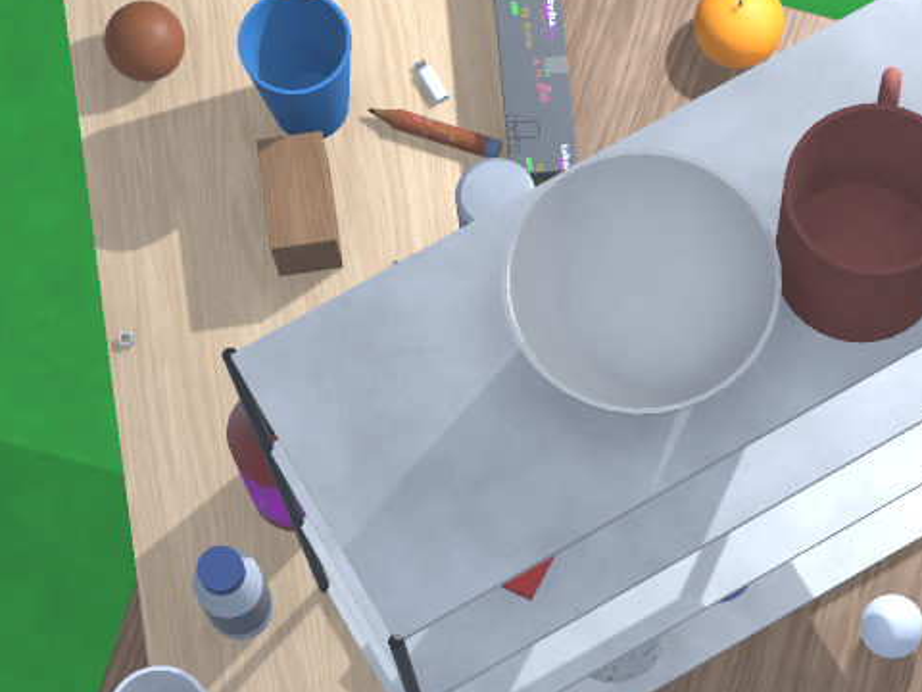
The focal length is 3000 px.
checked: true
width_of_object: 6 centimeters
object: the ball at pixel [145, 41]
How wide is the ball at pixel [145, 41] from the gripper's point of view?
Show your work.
True span = 6.0 cm, as given
There's nothing to calculate: the width is 6.0 cm.
